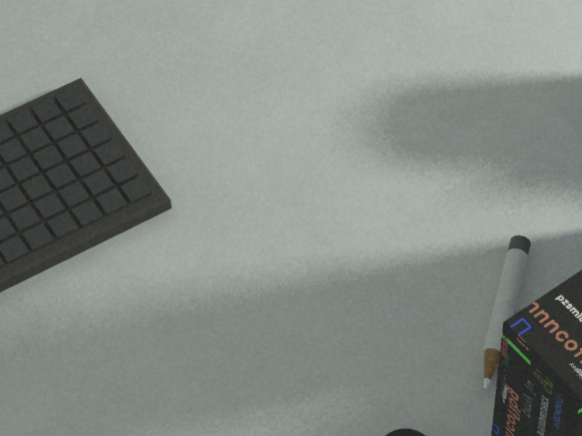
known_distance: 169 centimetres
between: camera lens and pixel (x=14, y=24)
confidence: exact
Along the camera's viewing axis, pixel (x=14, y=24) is 169 centimetres out.
